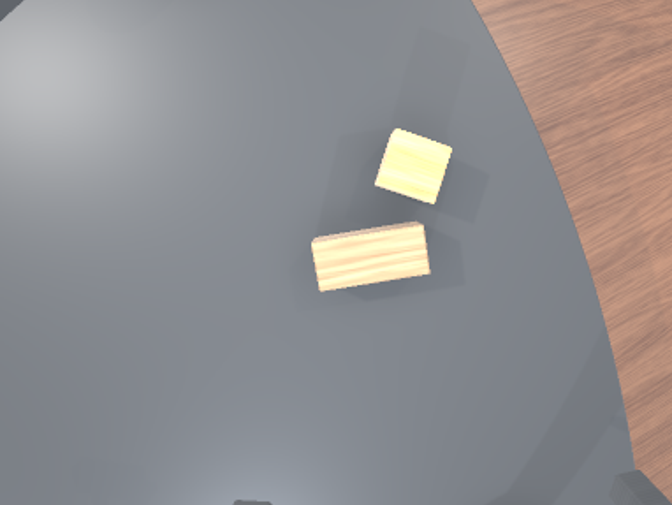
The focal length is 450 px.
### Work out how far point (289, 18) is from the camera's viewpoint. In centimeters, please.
32cm.

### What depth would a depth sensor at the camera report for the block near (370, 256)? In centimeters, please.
30.7cm.

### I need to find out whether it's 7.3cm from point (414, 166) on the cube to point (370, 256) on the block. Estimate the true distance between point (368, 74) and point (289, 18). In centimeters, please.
7.7cm.

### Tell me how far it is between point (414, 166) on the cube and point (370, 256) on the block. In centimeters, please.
6.7cm.

